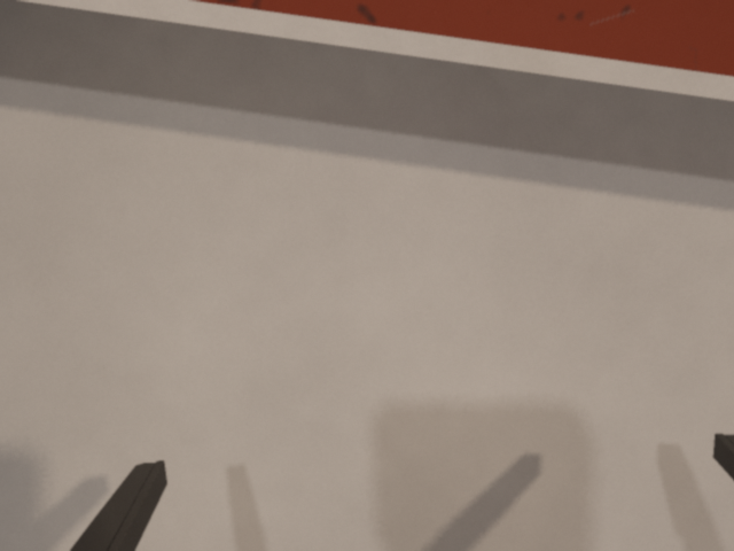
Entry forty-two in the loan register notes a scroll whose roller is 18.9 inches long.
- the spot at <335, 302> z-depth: 7.3 inches
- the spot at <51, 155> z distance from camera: 7 inches
